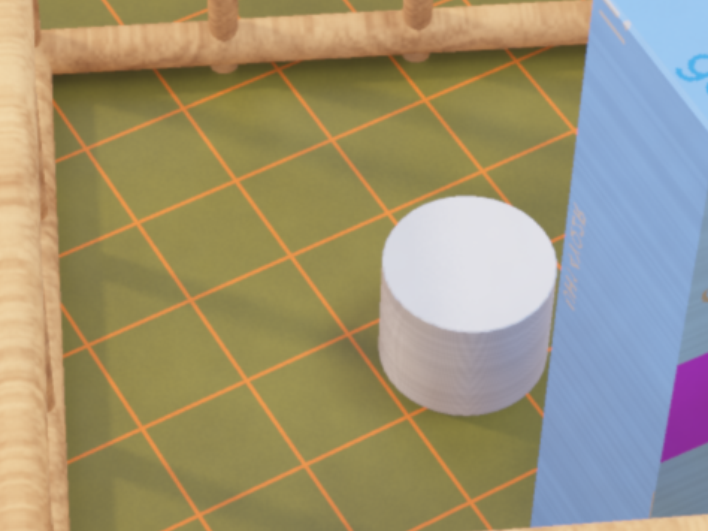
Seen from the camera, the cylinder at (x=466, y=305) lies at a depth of 64cm.
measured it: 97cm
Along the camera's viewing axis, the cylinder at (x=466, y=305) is 97cm out.
